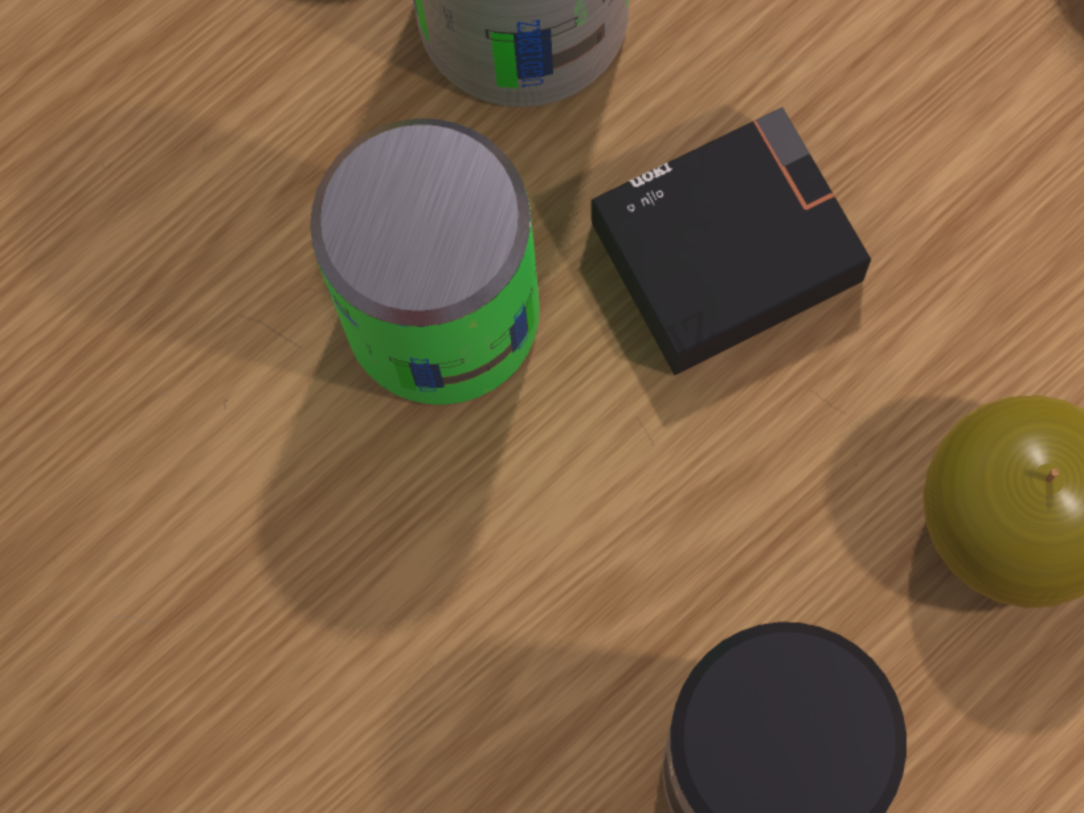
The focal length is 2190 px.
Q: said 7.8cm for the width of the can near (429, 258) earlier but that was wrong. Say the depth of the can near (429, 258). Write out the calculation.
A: Physical span: about 7.0 cm
Edge pixels: (324, 275), (532, 248)
Span in pixels = sqrt((532 - 324)^2 + (275 - 248)^2) = 210 px
Distance = focal length * physical span / span in pixels = 2190 * 7.0 / 210 = 73.0 cm
